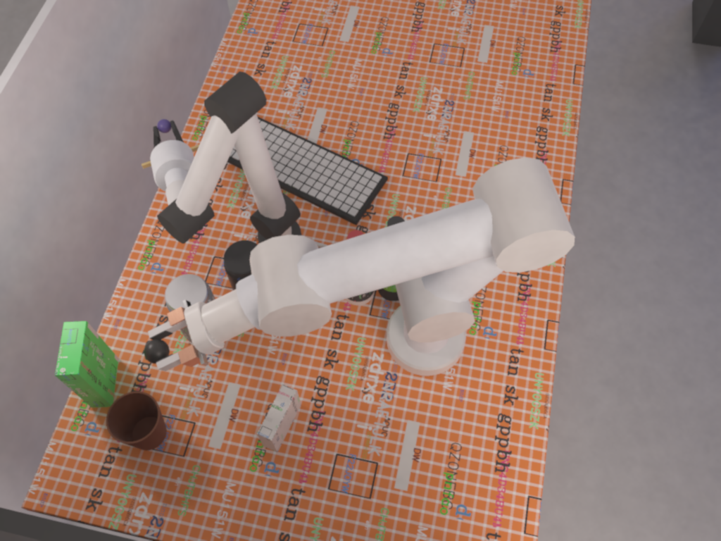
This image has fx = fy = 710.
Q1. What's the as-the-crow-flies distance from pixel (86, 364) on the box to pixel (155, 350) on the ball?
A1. 134 mm

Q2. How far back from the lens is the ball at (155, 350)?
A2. 1122 mm

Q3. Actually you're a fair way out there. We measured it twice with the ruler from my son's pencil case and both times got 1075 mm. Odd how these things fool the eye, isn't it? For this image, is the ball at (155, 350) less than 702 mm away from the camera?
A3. no

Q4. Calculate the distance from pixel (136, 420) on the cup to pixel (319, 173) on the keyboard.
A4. 579 mm

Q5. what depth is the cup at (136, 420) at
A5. 1200 mm

